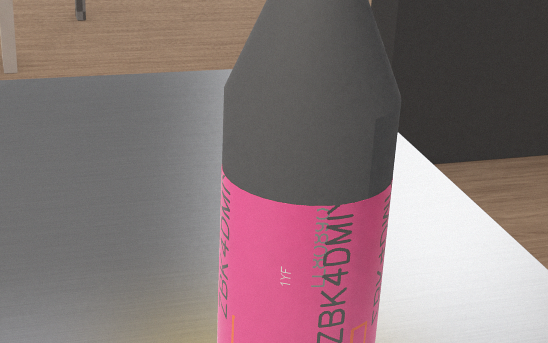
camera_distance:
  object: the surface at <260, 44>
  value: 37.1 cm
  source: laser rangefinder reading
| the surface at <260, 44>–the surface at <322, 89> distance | 3.2 cm |
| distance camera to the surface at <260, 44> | 37.1 cm |
